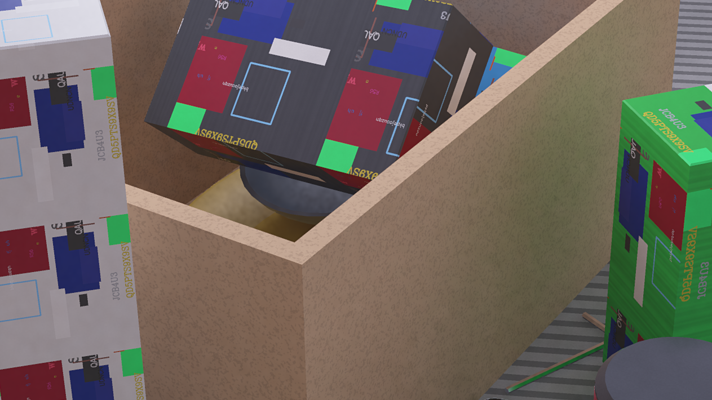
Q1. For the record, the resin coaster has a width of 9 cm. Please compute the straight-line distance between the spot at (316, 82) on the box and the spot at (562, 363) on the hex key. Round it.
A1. roughly 20 cm

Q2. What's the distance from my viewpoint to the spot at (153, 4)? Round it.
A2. roughly 97 cm

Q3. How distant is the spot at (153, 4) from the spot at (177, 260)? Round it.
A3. roughly 28 cm

